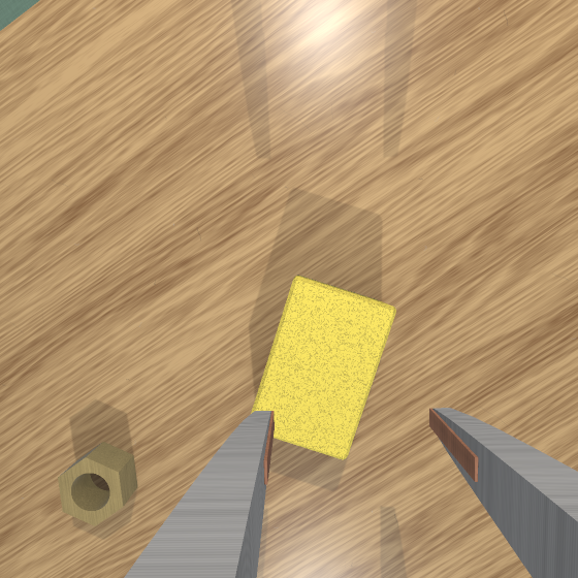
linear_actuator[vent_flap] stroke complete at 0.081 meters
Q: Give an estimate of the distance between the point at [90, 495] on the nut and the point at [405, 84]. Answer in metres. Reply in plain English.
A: The distance is about 0.33 metres.
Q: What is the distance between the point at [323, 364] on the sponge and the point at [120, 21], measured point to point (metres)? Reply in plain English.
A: The distance is about 0.245 metres.
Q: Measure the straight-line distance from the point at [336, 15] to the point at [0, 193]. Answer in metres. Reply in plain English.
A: They're about 0.241 metres apart.
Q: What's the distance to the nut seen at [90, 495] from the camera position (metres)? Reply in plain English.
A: I'd estimate 0.233 metres.
